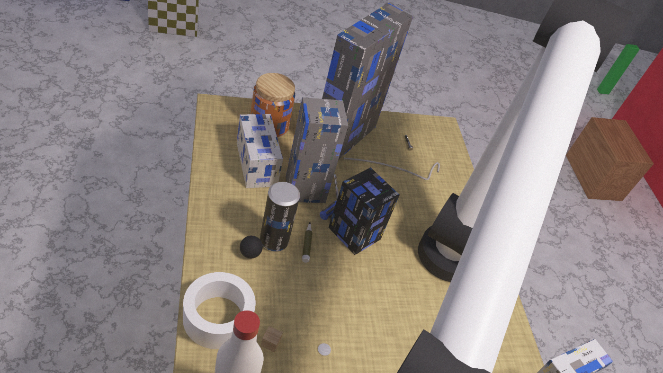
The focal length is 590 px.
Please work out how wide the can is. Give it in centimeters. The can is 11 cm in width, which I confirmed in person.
11 cm

